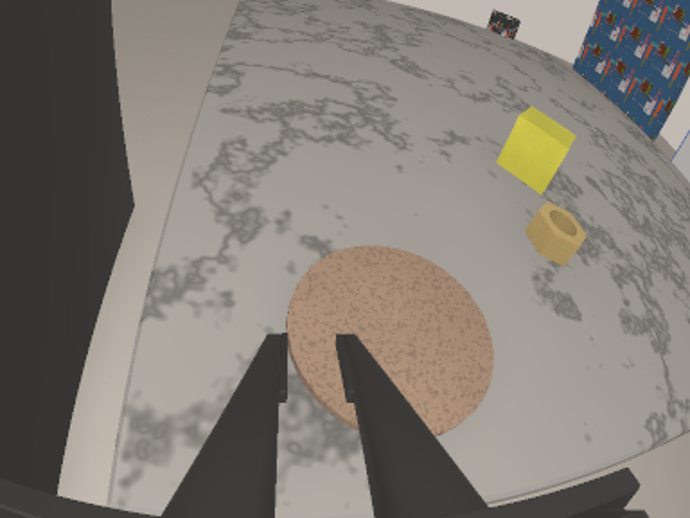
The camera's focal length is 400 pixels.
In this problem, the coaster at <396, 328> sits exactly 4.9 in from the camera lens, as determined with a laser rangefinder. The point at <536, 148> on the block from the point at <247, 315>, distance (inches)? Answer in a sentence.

I get 7.3 in.

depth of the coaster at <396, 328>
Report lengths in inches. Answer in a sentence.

The depth is 4.9 in.

